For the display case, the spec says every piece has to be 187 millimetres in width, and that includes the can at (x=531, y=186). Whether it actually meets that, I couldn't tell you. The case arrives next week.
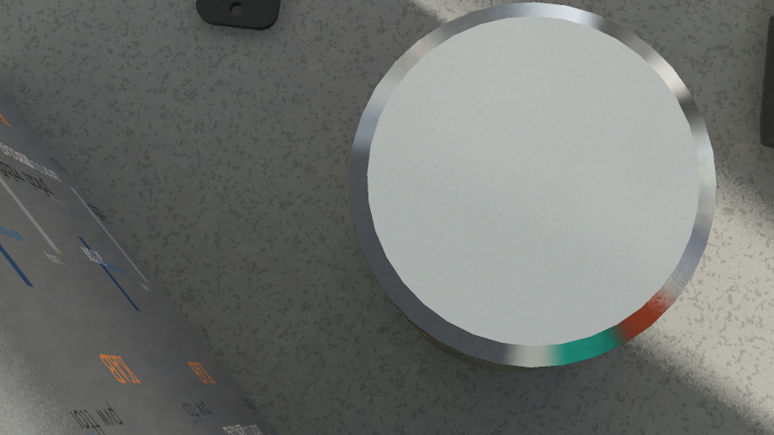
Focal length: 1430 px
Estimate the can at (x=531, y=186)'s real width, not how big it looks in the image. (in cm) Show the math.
Depth ≈ 28.5 cm
Edges: (355, 229), (709, 140)
Size in the image = √((709 - 355)² + (229 - 140)²) = 365 px
Physical size = depth · size in the image / focal length = 28.5 · 365 / 1430 = 7.3 cm
